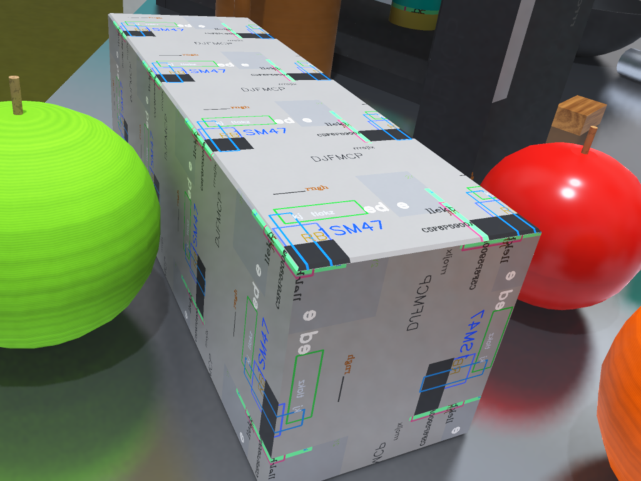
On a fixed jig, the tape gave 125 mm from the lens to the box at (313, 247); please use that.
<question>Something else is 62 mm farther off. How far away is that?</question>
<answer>That comes to 187 mm.</answer>
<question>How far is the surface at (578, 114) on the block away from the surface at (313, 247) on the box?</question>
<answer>360 mm</answer>
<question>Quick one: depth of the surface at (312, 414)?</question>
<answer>The camera is 144 mm from the surface at (312, 414).</answer>
